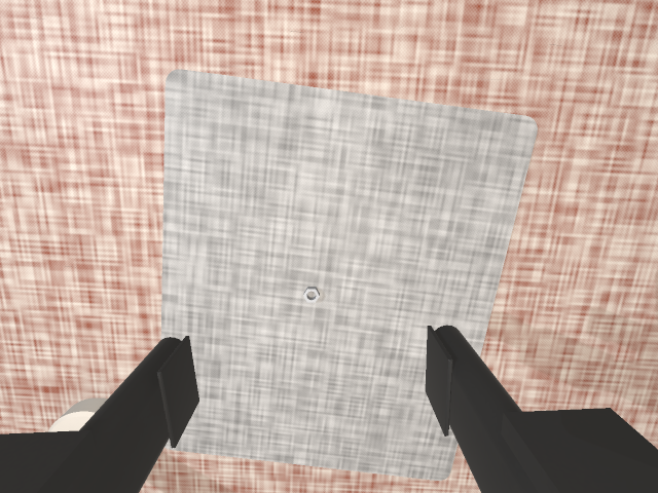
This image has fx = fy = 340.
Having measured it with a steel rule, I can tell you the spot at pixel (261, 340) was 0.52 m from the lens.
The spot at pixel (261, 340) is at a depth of 0.52 m.
